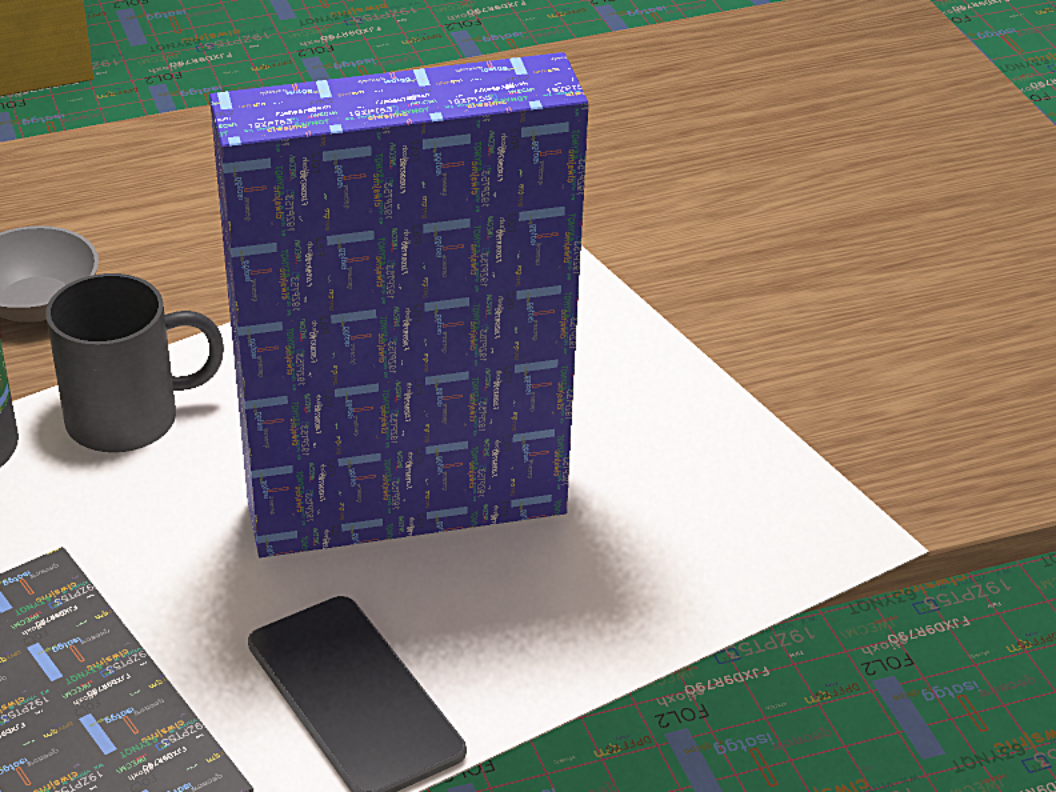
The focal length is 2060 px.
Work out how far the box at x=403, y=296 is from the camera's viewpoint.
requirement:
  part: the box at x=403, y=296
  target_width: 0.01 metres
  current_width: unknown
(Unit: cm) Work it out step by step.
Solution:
Physical span ≈ 20.2 cm
Endpoints: (231, 321), (578, 289)
Span in the image = √((578 - 231)² + (321 - 289)²) = 348 px
Depth = focal length · physical span / span in the image = 2060 · 20.2 / 348 = 119.6 cm
